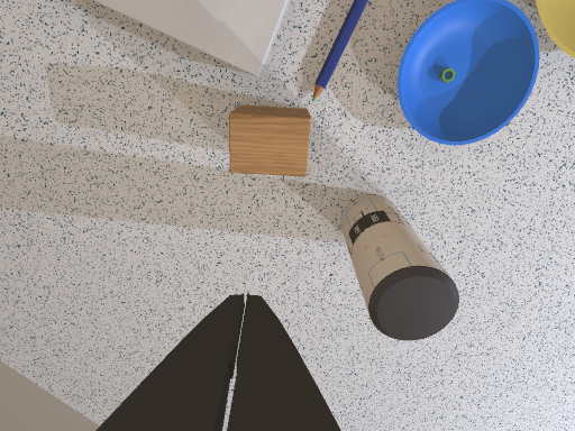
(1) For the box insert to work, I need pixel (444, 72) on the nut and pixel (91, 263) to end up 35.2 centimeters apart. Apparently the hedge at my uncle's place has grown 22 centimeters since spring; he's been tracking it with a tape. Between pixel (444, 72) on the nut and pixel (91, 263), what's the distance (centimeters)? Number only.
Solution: 36.1
